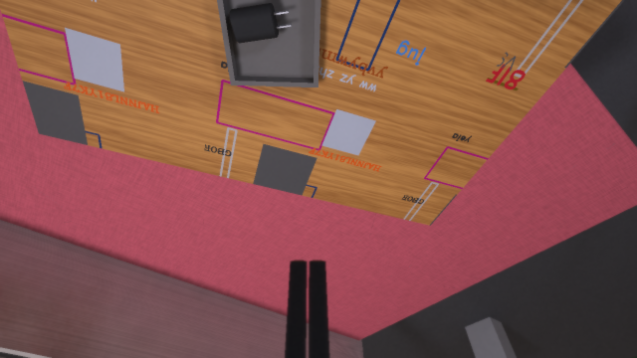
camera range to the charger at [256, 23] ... 31 centimetres
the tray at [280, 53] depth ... 35 centimetres
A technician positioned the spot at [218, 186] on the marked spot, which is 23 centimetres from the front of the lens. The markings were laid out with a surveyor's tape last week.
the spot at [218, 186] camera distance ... 23 centimetres
